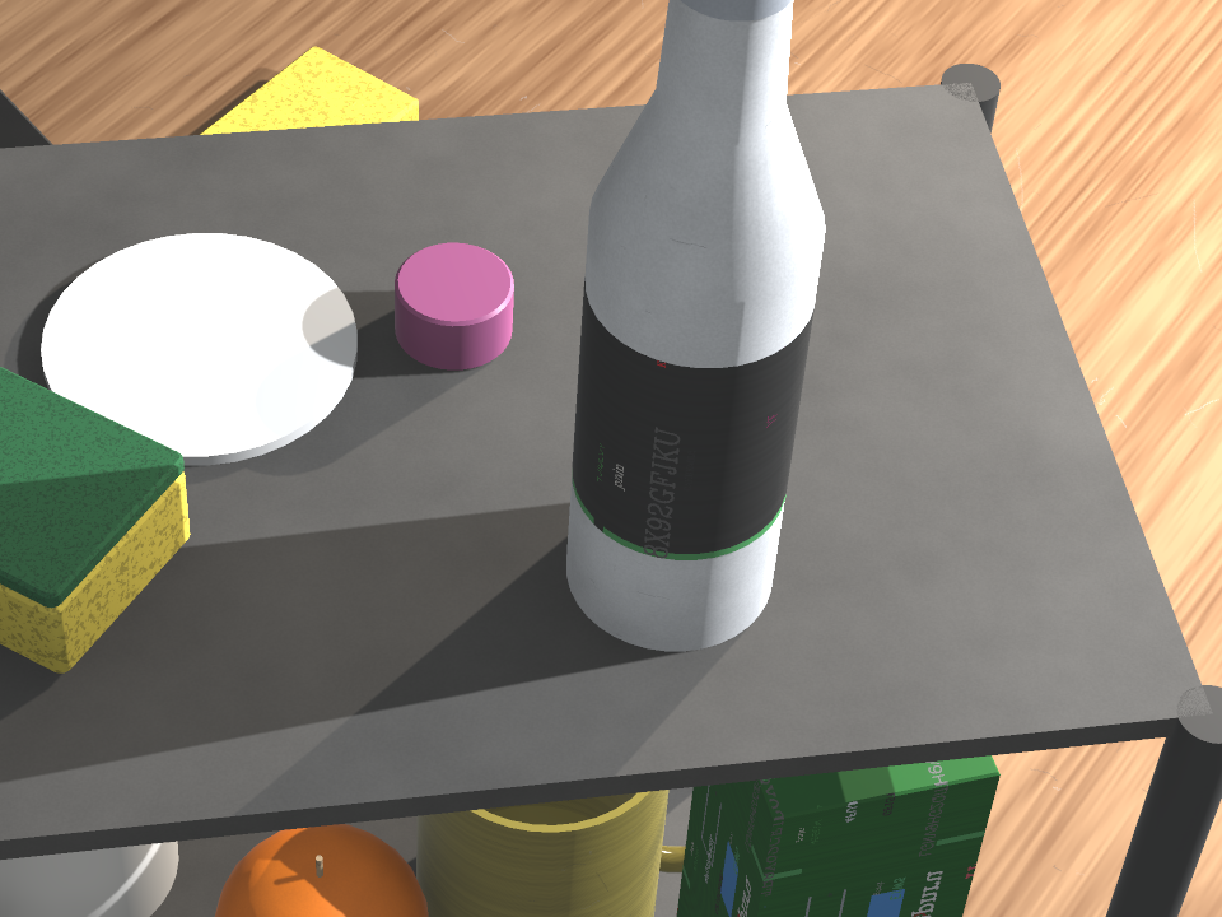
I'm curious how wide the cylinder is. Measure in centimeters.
3.6 cm
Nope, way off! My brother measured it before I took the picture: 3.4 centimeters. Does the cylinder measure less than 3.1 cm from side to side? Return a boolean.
false
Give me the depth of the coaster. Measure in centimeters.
81.8 cm
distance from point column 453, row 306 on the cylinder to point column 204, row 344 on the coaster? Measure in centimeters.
7.5 cm
